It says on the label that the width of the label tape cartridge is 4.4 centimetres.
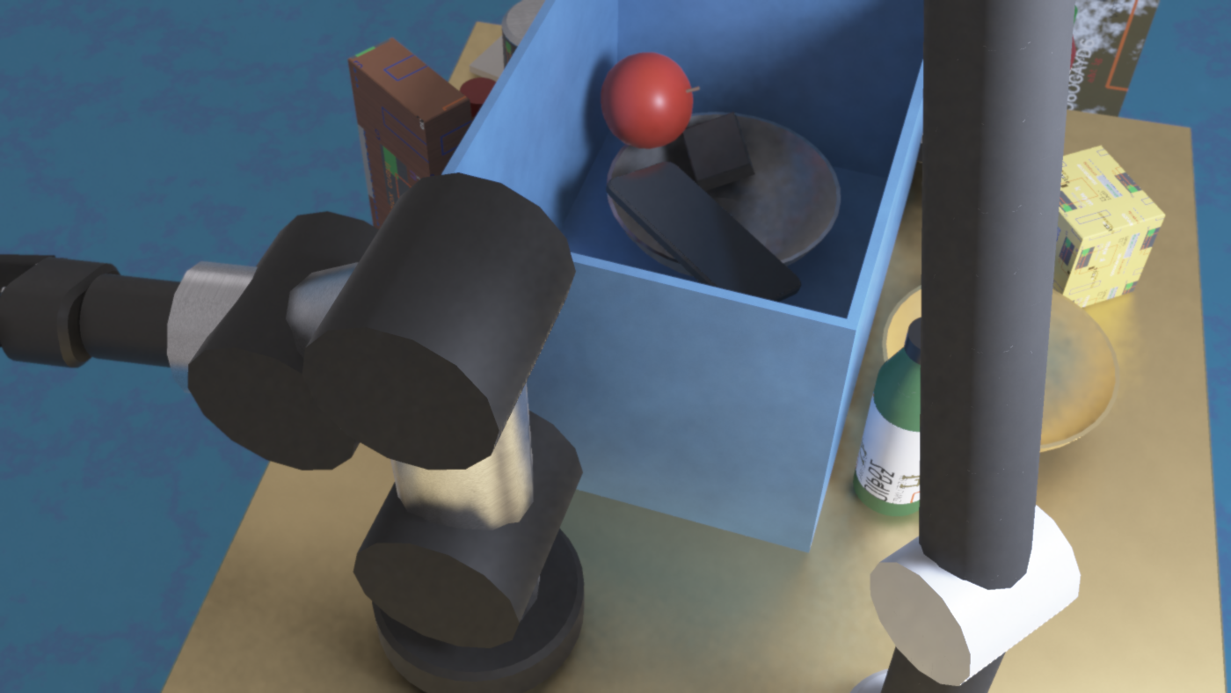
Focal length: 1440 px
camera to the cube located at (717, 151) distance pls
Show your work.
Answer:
Actual size ≈ 4.4 cm
Endpoints: (690, 160), (745, 143)
Apparent size = √((745 − 690)² + (160 − 143)²) = 58 px
Depth = focal length × actual size ÷ apparent size = 1440 × 4.4 ÷ 58 = 109.2 cm
